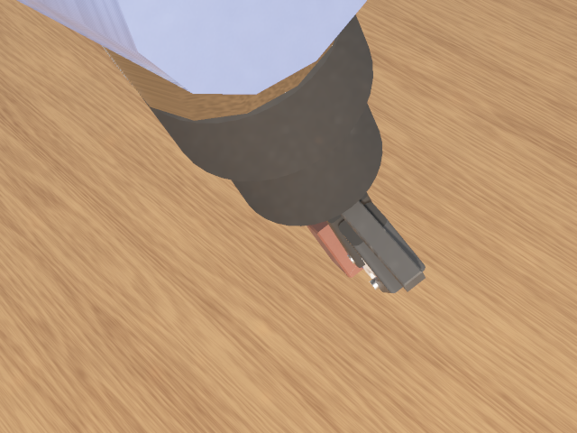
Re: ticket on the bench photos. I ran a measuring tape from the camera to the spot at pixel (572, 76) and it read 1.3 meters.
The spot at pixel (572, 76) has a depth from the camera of 1.3 meters.
